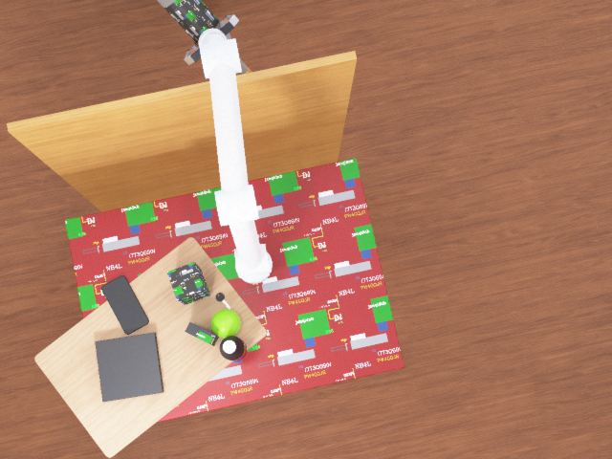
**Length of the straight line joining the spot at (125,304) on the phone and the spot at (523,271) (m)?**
1.53 metres

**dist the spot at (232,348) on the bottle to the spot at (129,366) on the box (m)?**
0.34 metres

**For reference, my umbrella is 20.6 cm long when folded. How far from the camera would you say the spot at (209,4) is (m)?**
3.66 metres

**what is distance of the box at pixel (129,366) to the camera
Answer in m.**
2.57 metres

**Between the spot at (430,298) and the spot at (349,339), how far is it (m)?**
0.95 metres

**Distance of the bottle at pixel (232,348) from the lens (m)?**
2.38 metres

